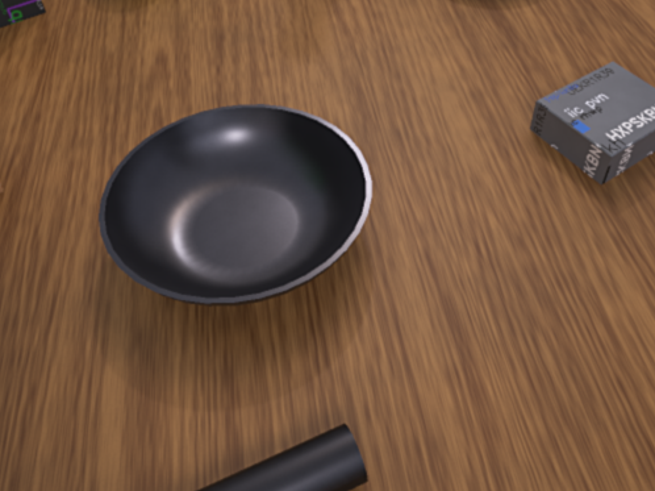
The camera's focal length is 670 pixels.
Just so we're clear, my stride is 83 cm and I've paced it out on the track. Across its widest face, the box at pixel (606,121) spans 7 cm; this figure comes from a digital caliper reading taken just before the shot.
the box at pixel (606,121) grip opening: 7 cm.
